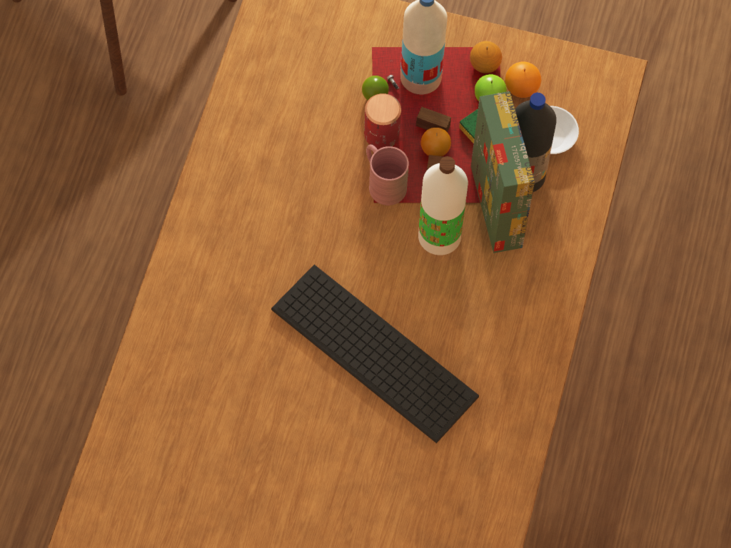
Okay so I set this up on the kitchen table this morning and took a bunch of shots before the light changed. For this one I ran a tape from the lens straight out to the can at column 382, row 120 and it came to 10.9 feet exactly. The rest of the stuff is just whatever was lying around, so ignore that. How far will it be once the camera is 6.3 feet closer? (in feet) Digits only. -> 4.6
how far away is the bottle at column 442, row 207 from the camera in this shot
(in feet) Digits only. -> 10.4
